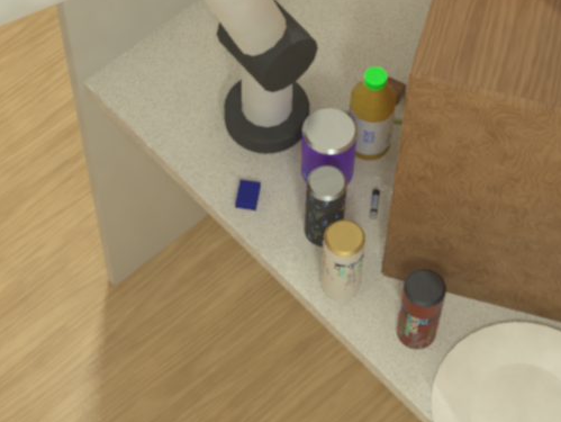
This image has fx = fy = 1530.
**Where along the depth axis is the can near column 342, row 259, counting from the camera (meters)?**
Around 1.94 m.

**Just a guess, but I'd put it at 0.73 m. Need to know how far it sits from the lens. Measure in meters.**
1.94 m, roughly.

